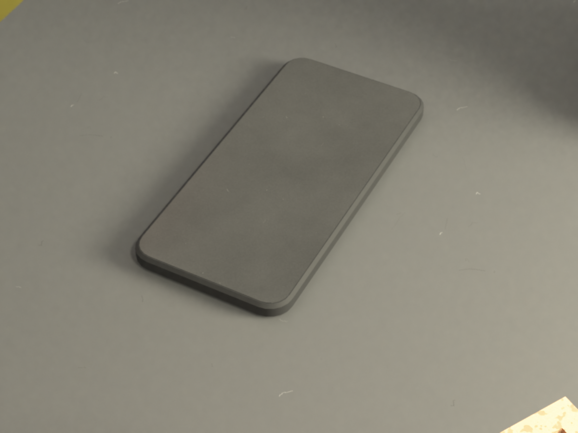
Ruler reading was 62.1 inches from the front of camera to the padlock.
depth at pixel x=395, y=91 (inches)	25.5
